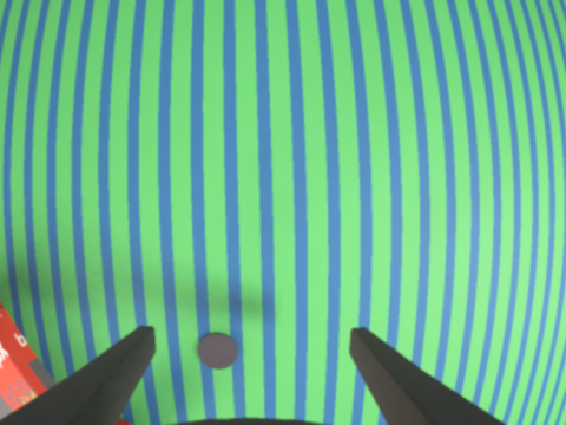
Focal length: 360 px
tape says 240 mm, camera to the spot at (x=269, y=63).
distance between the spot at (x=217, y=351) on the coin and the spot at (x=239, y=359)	18 mm.
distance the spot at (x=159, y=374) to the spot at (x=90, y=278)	91 mm.
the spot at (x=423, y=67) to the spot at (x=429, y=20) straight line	46 mm.
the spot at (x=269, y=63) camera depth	240 mm.
